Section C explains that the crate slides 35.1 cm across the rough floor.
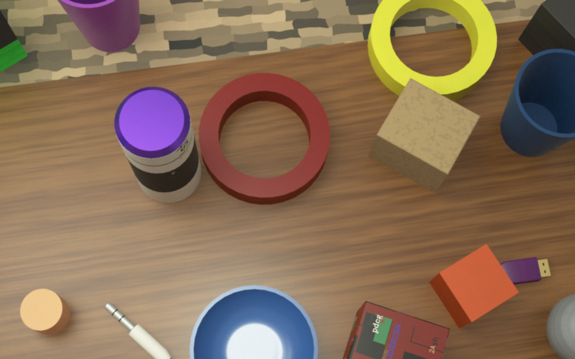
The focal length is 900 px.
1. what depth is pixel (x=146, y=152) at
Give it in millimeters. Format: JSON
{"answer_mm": 621}
